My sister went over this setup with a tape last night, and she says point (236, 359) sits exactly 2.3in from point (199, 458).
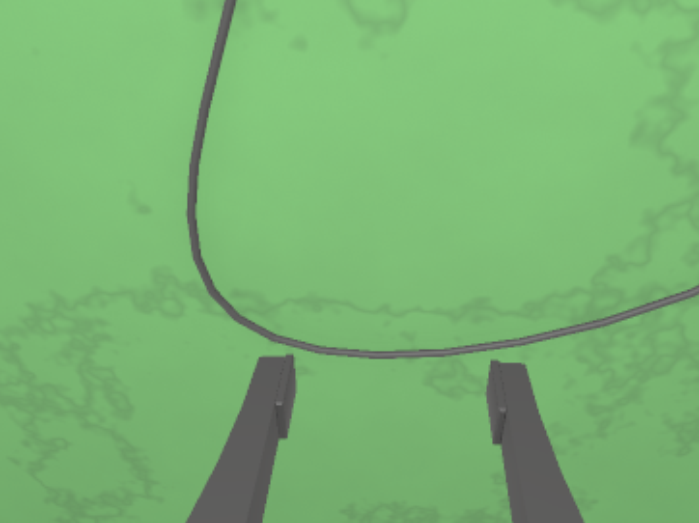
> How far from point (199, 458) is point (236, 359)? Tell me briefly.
2.3in, going by the figure you gave.
